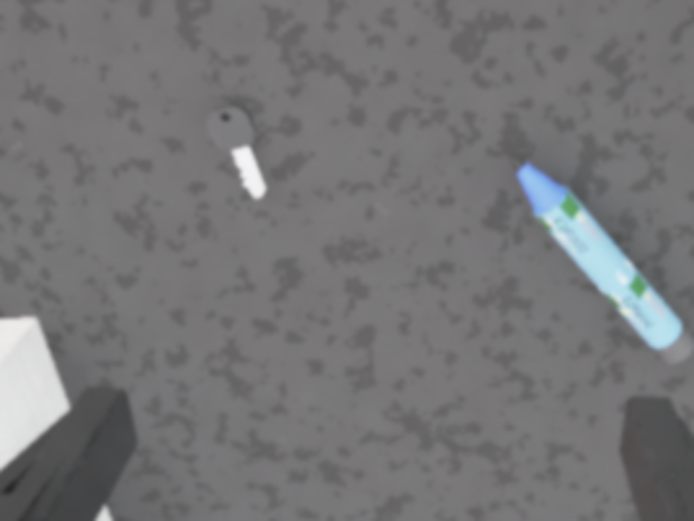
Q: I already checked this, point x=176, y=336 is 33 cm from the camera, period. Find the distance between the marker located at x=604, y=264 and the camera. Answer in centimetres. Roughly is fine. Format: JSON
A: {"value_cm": 28}
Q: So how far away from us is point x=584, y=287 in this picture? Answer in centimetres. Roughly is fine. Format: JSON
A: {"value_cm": 30}
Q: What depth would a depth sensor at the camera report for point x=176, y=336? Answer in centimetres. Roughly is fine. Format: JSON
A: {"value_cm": 33}
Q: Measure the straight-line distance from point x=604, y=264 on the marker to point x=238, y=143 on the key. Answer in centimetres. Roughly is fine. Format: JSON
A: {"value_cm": 14}
